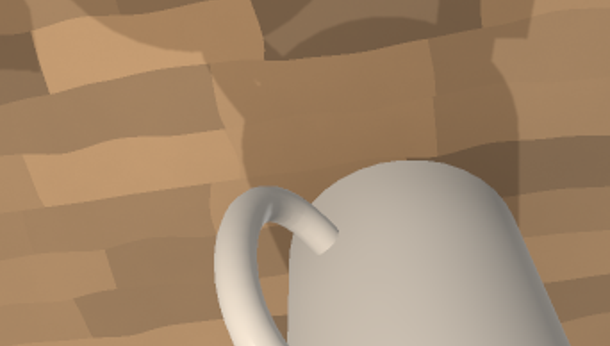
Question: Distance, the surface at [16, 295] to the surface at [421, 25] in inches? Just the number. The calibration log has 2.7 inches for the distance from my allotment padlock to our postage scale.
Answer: 6.6

